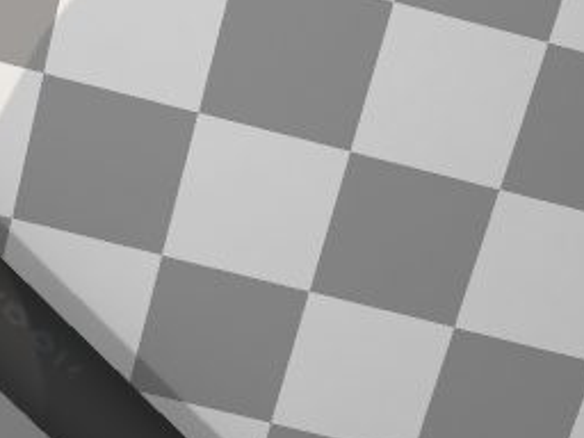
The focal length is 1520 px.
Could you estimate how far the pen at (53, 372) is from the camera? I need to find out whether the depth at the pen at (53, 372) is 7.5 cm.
11.5 cm
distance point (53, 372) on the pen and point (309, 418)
2.2 cm
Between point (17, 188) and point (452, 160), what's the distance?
3.4 cm
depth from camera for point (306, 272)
12 cm
